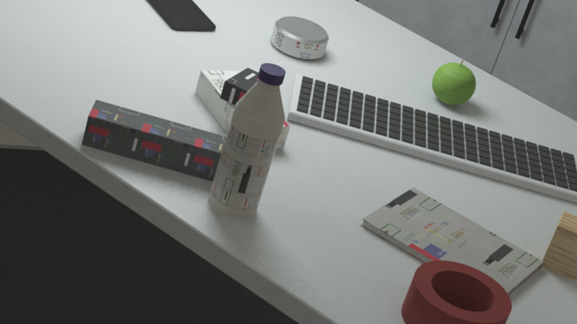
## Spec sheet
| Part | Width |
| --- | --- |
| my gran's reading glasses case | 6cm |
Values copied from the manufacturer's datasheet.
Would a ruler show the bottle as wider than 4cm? yes
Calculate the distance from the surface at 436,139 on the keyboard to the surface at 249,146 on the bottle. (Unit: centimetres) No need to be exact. 43
